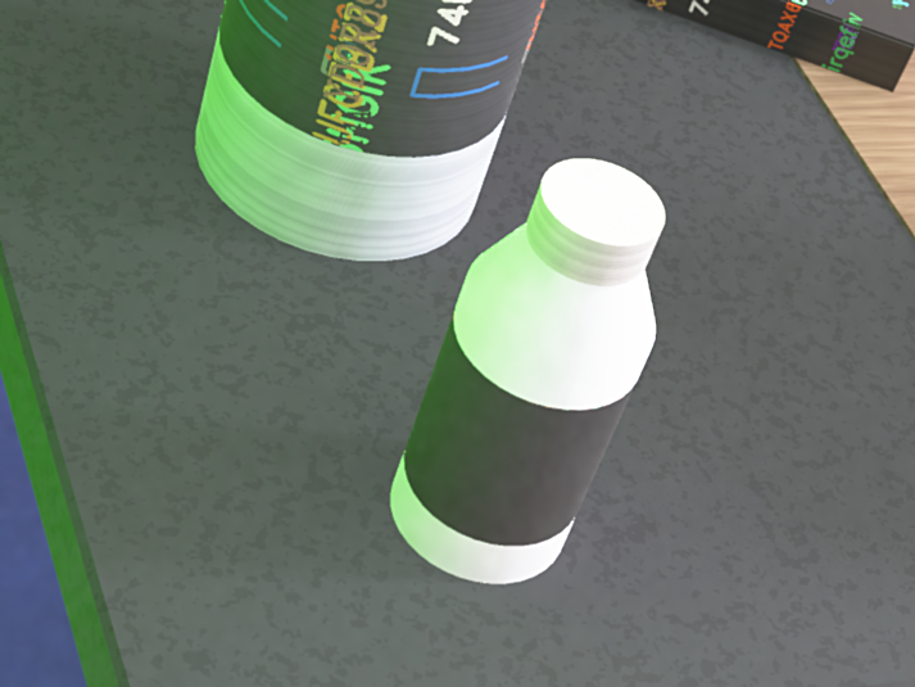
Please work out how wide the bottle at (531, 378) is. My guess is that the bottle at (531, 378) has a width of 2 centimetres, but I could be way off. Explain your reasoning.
Distance ≈ 52.6 cm
Edges: (446, 331), (623, 408)
Apparent size = √((623 - 446)² + (408 - 331)²) = 193 px
Focal length ≈ 2160 px
Physical size = distance × apparent size / focal length = 52.6 × 193 / 2160 = 4.7 cm
